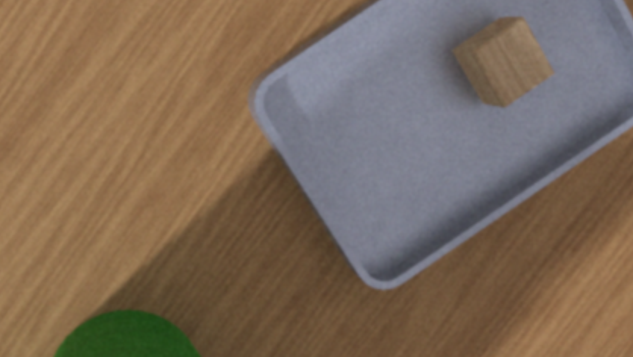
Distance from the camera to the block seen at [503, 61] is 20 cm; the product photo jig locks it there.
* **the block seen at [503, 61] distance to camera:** 20 cm
